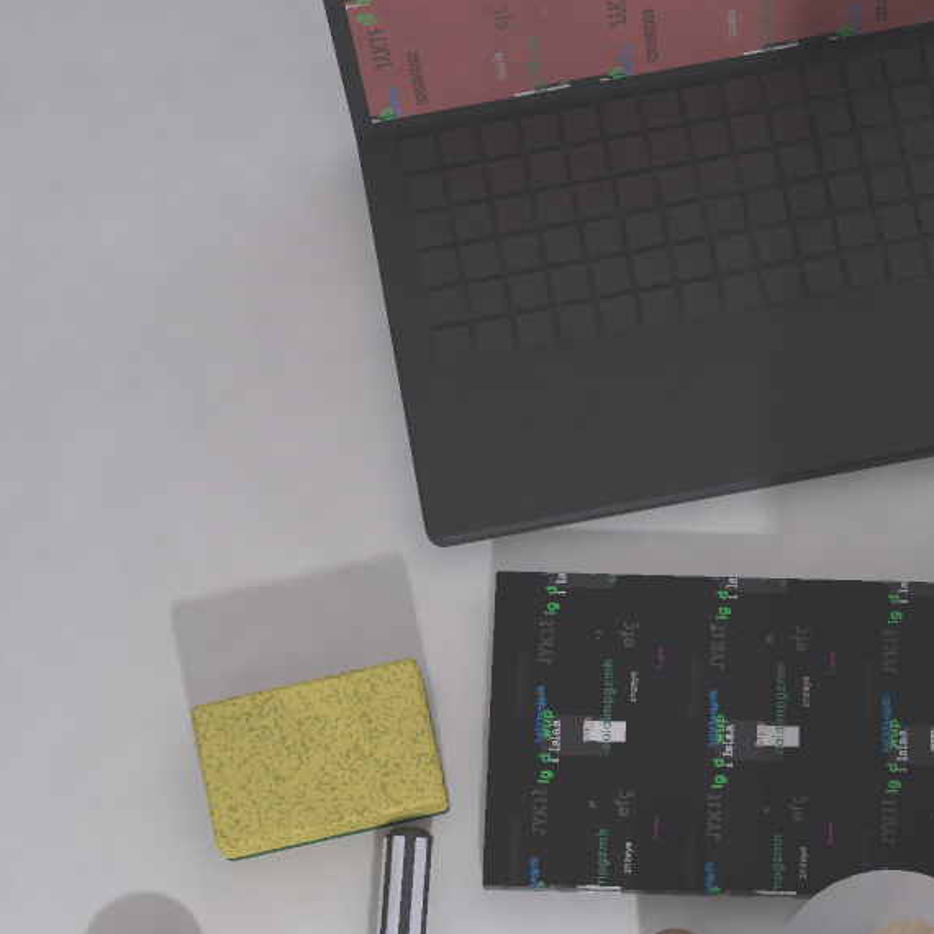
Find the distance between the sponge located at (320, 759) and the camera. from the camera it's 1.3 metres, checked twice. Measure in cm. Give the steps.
Distance = 130.0 cm (your figure)
Answer: 130.0 cm
